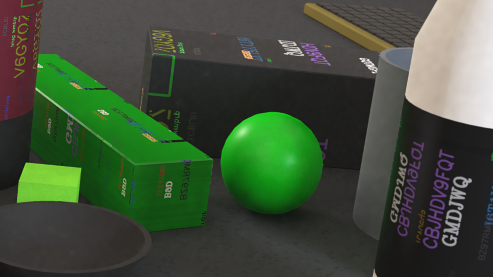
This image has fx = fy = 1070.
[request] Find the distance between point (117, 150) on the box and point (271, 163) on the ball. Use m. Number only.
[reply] 0.081
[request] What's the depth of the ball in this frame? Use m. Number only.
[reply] 0.565
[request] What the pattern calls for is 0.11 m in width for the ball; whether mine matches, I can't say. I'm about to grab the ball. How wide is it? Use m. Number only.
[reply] 0.056
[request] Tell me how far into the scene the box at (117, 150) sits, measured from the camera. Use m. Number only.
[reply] 0.544
